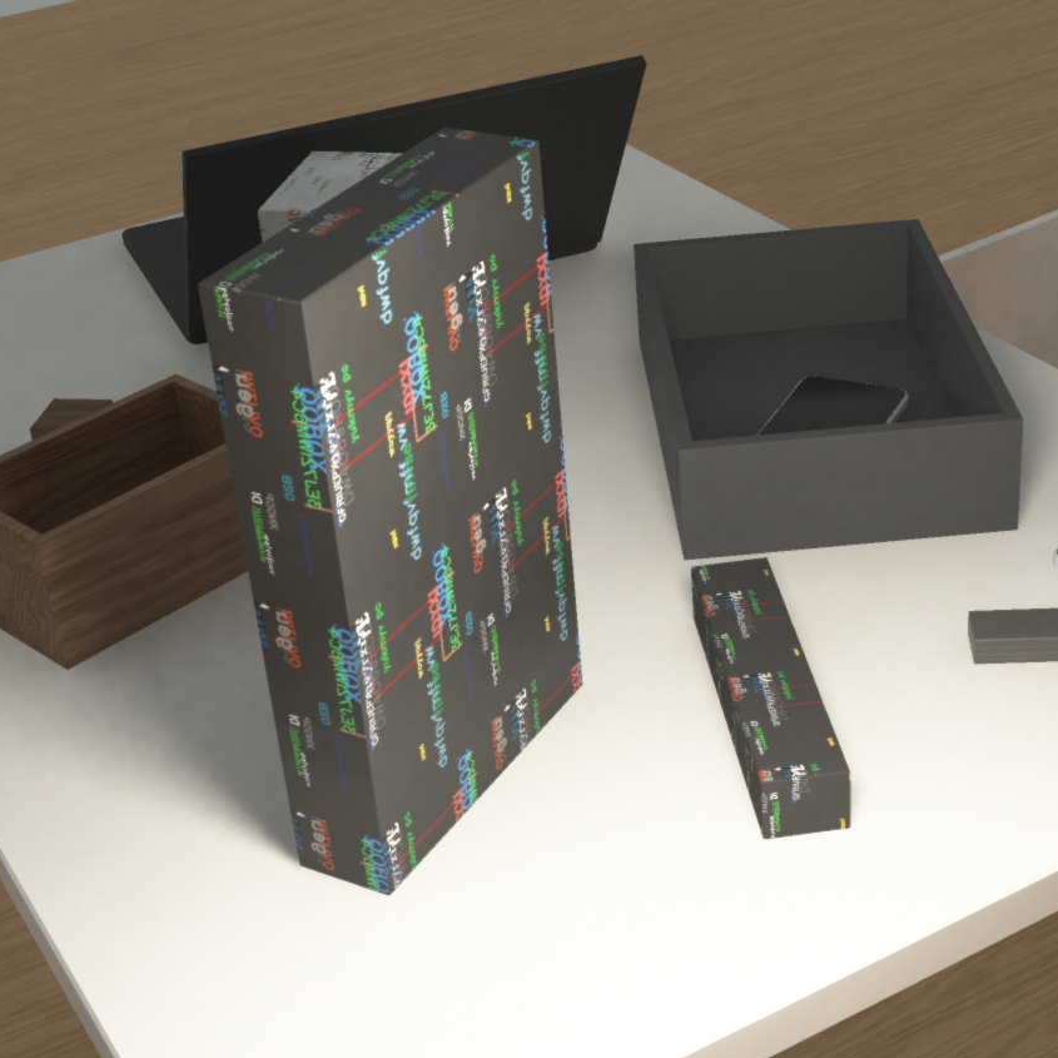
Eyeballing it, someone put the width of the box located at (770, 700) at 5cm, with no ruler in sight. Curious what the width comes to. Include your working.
Depth ≈ 106.8 cm
Edges: (724, 712), (816, 683)
Size in pixels = sqrt((816 - 724)^2 + (712 - 683)^2) = 96 px
Focal length ≈ 2100 px
Actual size = depth * size in pixels / focal length = 106.8 * 96 / 2100 = 4.9 cm
